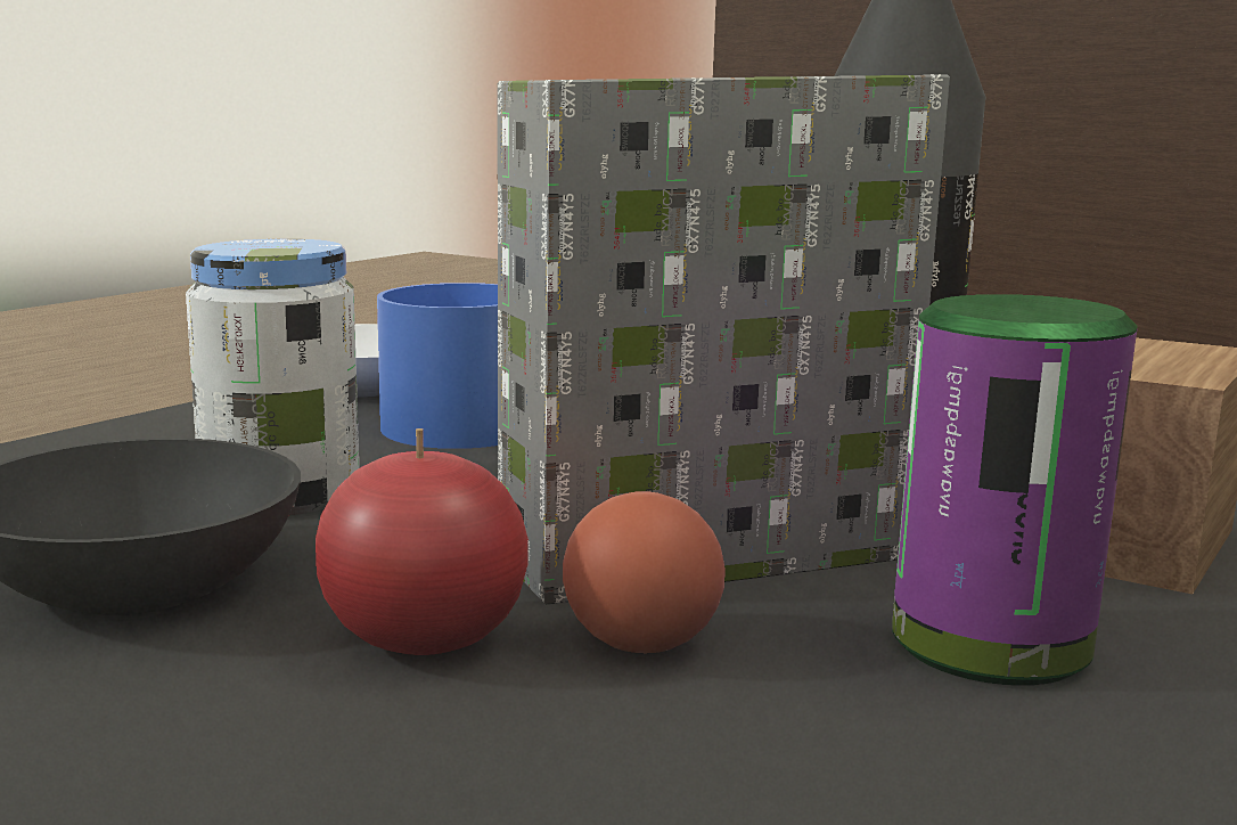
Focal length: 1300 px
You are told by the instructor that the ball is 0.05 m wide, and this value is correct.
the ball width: 0.05 m.
